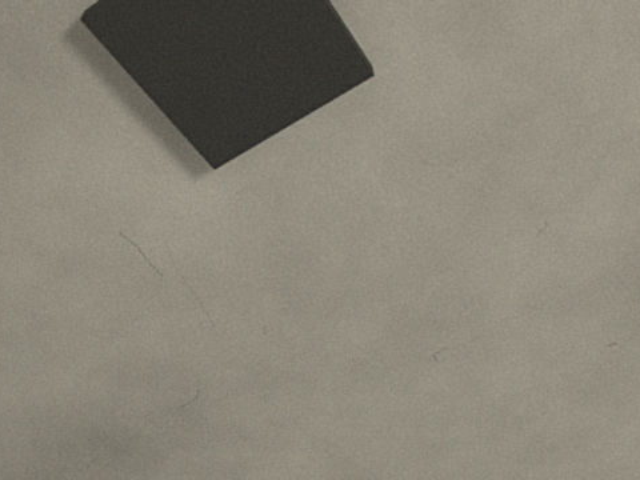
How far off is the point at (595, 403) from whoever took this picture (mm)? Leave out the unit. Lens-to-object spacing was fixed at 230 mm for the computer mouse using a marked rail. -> 259
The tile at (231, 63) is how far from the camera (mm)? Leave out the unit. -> 170
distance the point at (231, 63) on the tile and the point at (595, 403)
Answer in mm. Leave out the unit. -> 175
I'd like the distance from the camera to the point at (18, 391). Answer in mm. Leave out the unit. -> 242
